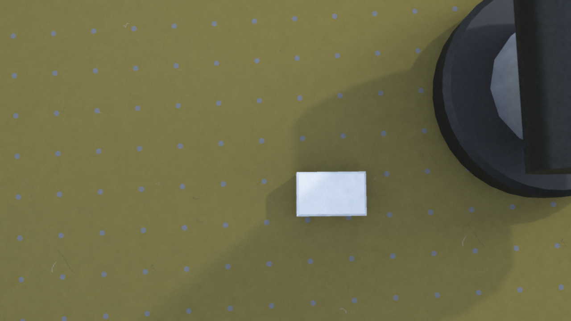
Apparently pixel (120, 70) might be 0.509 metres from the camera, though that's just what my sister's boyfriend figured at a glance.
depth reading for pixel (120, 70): 0.436 metres
